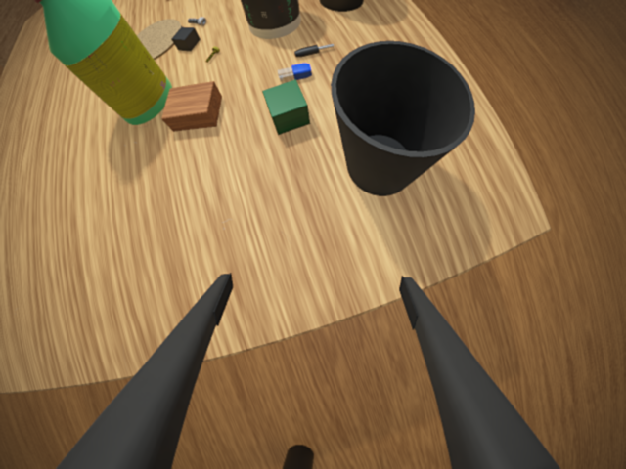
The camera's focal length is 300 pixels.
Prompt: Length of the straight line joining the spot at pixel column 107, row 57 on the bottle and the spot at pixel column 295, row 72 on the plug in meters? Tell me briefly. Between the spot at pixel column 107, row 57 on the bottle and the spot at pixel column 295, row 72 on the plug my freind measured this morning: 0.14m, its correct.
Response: I get 0.14m.

